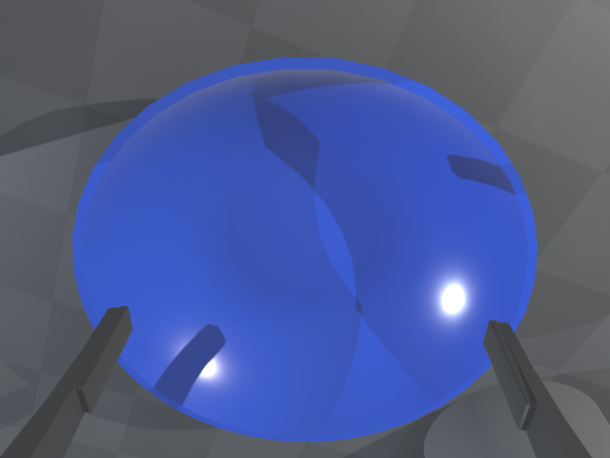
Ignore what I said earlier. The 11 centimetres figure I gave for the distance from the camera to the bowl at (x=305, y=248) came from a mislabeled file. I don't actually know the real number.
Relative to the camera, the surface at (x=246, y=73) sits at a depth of 12.9 centimetres.
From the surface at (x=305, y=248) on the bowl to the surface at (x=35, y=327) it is 13.2 centimetres.
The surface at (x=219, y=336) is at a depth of 20.7 centimetres.
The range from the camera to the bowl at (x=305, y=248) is 19.7 centimetres.
